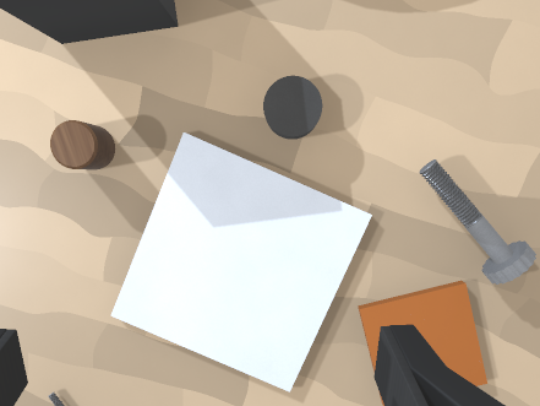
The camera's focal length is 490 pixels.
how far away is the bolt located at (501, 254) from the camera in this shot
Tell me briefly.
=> About 227 millimeters.
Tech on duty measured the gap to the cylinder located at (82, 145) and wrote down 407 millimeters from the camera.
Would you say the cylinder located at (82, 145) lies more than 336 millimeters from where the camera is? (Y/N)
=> Y
